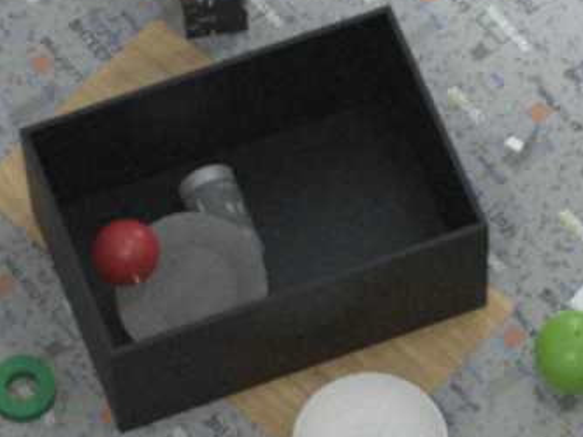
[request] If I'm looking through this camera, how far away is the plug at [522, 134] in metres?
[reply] 4.52 metres
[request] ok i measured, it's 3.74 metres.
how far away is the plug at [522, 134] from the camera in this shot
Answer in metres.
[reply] 3.74 metres
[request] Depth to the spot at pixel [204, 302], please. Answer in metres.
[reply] 3.65 metres
